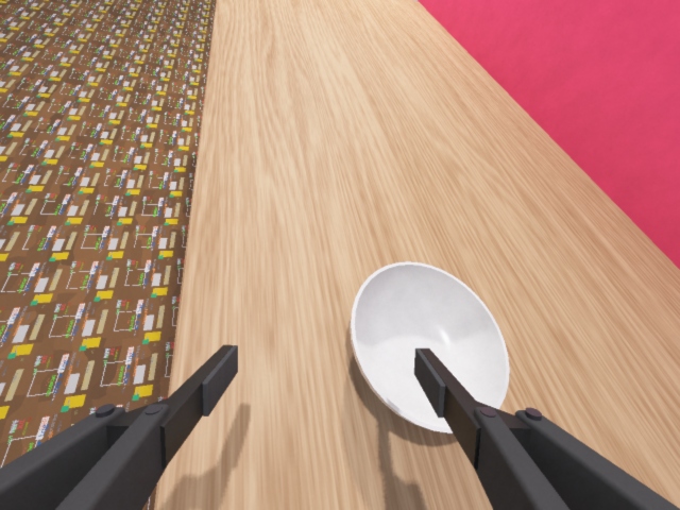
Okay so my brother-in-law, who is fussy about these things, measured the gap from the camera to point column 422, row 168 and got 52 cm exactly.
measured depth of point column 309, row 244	35.6 cm.
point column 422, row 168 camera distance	52 cm.
